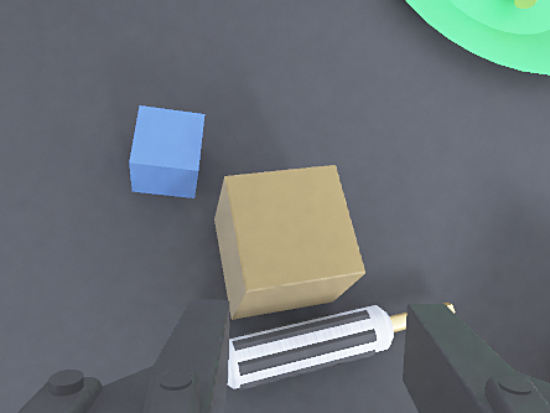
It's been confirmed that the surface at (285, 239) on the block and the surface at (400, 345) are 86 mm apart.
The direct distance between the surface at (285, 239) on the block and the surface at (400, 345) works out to 86 mm.
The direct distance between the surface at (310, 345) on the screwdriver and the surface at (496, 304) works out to 107 mm.
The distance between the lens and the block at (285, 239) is 217 mm.
